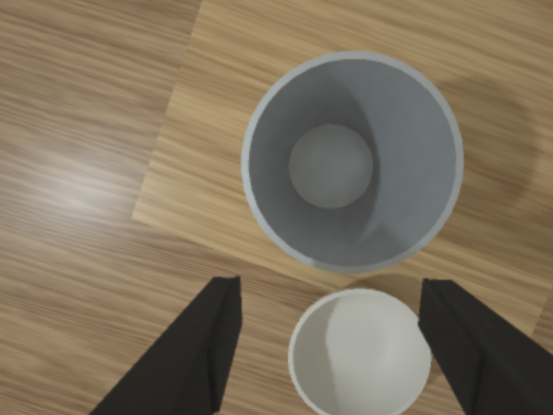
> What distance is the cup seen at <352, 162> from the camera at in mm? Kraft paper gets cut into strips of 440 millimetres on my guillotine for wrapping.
223
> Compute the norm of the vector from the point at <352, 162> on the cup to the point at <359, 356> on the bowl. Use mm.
136
